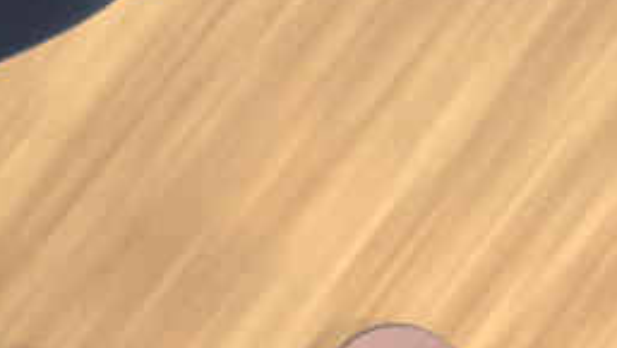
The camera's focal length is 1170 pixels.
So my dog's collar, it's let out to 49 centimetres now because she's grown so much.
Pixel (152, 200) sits 15.4 centimetres from the camera.
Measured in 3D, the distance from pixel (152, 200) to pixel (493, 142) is 4.7 centimetres.
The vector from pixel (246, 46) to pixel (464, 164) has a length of 3.4 centimetres.
